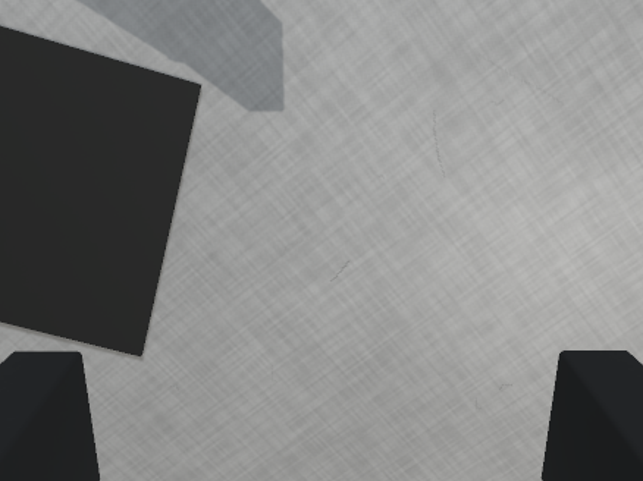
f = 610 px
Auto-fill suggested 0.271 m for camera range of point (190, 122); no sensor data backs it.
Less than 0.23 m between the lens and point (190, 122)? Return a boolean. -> true
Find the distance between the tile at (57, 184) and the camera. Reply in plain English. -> The distance from the camera to the tile at (57, 184) is 0.19 m.
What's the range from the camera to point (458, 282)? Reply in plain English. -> The distance between the lens and point (458, 282) is 0.204 m.
